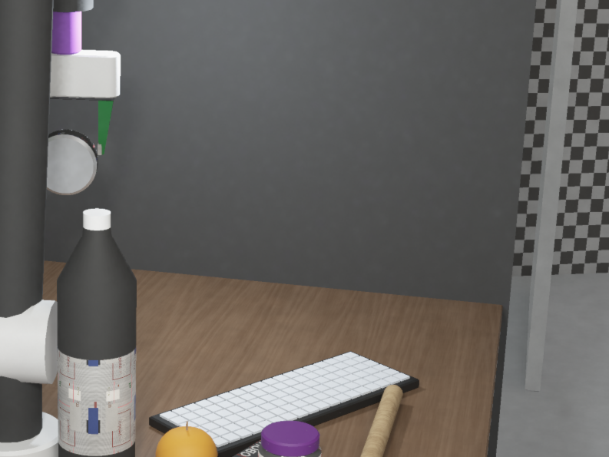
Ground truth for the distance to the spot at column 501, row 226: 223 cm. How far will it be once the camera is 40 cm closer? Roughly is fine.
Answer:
183 cm
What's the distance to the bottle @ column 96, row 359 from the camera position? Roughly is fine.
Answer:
156 cm
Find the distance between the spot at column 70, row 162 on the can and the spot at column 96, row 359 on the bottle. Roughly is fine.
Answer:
42 cm
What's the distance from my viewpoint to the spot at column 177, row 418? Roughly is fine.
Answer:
175 cm
